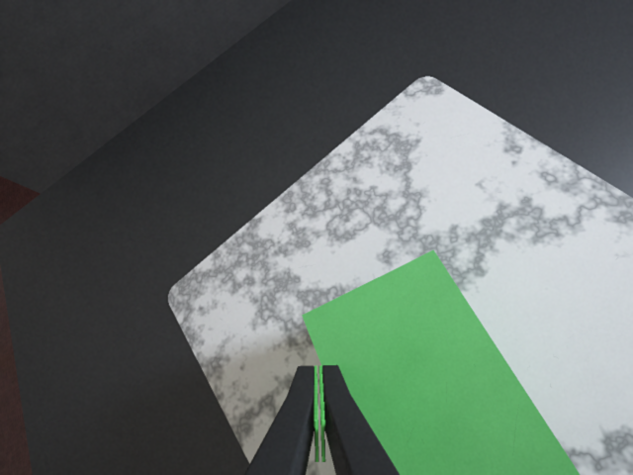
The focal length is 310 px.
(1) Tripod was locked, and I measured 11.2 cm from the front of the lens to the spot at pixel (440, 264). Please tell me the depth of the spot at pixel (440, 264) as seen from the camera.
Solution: 11.2 cm from the camera.
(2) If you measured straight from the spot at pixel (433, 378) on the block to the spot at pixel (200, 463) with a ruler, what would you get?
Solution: Straight line: 17.6 cm.
